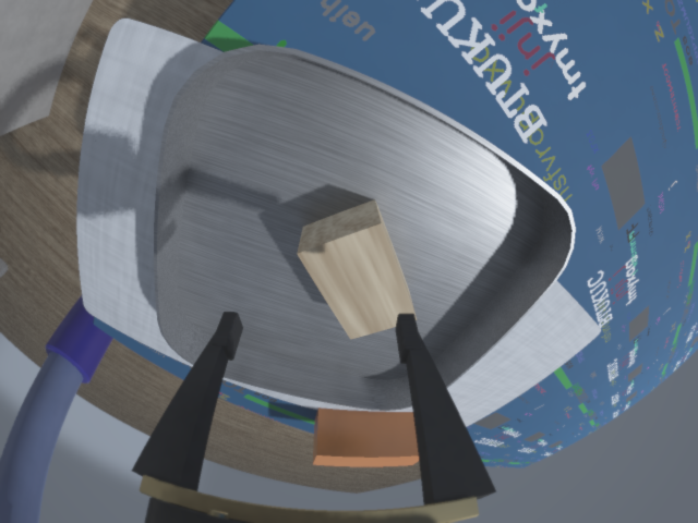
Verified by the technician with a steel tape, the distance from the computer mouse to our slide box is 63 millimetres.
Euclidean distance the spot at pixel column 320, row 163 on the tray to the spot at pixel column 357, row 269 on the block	60 millimetres
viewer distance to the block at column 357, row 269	154 millimetres
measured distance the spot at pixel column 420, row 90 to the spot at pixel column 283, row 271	138 millimetres
